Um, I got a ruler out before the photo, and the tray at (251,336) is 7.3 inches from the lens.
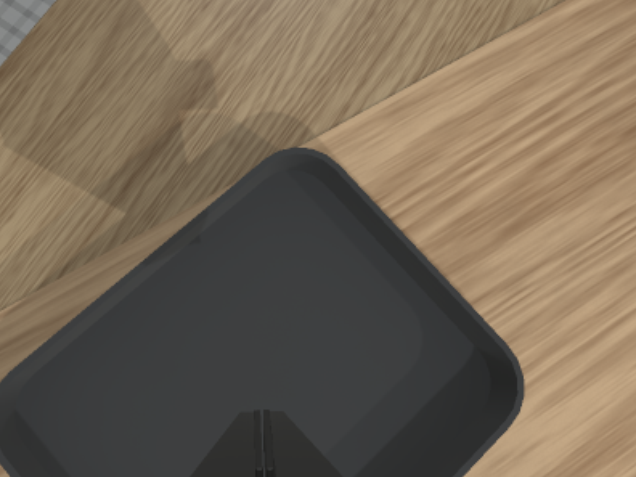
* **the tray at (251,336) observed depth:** 7.3 inches
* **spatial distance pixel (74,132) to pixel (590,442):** 8.9 inches
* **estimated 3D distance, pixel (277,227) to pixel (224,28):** 3.4 inches
